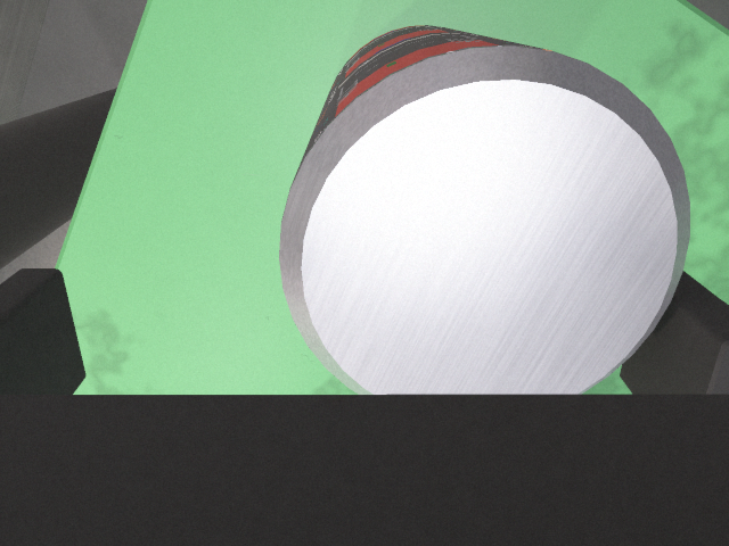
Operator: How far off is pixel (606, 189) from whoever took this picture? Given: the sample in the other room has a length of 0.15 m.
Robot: 0.083 m.
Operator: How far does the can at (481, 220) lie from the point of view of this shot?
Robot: 0.085 m.
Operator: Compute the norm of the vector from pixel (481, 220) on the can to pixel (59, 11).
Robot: 0.862 m.
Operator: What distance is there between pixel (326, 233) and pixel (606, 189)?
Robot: 0.042 m.
